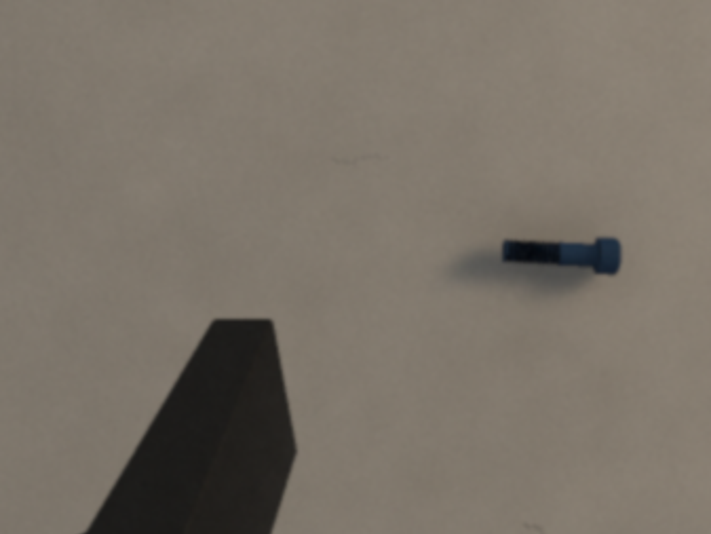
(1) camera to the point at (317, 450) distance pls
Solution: 0.18 metres.
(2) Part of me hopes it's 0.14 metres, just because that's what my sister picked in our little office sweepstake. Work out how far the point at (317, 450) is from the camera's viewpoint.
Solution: 0.18 metres.
